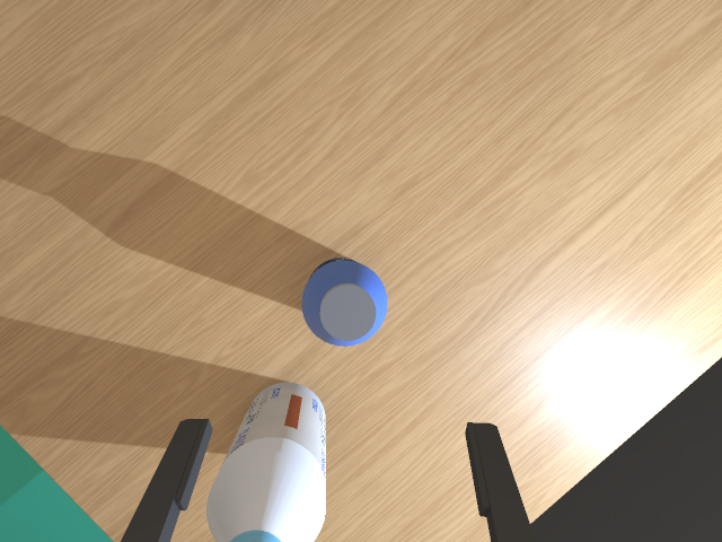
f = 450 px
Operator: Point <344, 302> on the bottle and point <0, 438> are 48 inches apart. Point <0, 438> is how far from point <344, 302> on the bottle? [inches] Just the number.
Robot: 48
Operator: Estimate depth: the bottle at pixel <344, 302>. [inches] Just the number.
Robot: 10.1
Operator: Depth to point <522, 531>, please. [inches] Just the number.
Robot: 4.1
